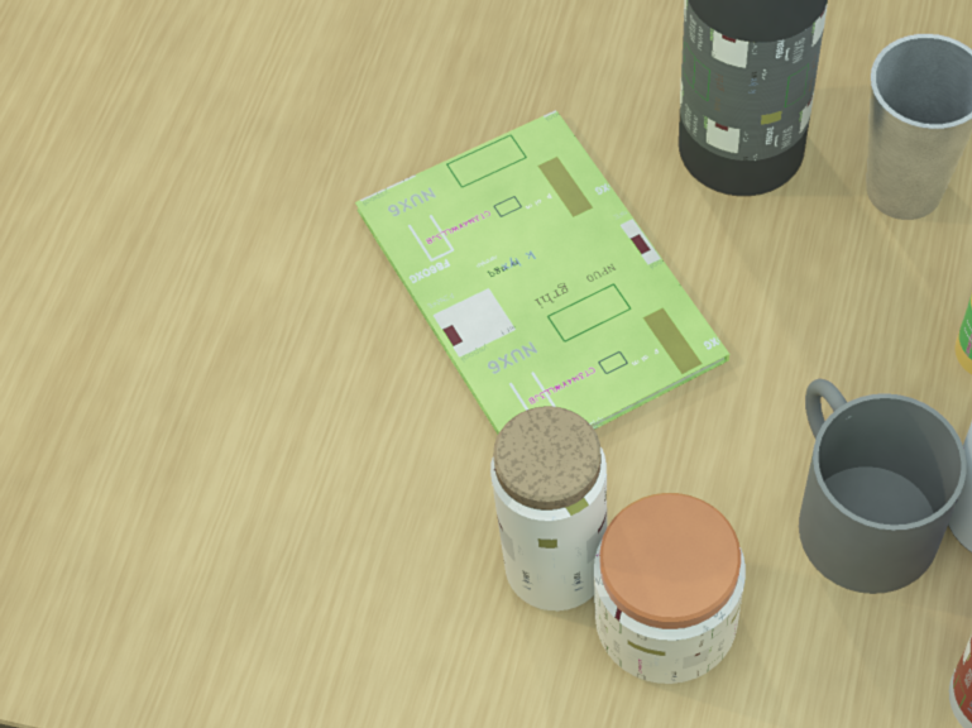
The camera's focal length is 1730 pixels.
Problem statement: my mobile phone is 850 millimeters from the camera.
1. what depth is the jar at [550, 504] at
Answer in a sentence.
It's roughly 912 millimeters from the lens.
